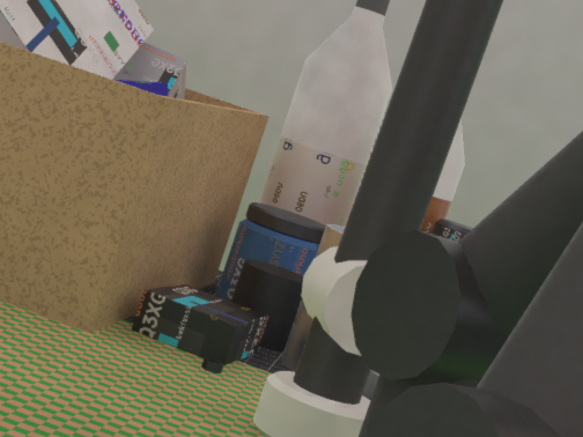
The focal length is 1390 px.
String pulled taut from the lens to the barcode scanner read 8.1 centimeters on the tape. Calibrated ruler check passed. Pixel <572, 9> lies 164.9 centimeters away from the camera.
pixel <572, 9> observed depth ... 164.9 centimeters.
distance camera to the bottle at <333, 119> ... 130.4 centimeters.
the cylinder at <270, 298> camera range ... 110.7 centimeters.
